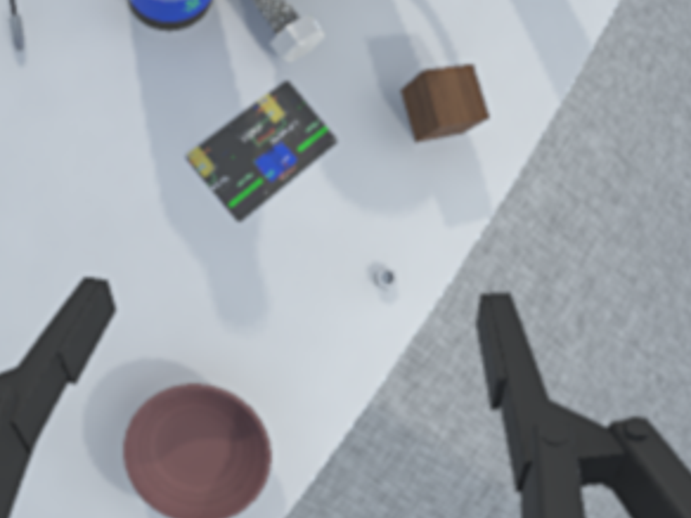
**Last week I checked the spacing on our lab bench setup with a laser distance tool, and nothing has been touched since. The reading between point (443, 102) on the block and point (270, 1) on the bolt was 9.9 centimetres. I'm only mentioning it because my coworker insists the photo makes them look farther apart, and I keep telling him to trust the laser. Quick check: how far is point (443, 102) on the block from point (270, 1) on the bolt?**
9.9 centimetres

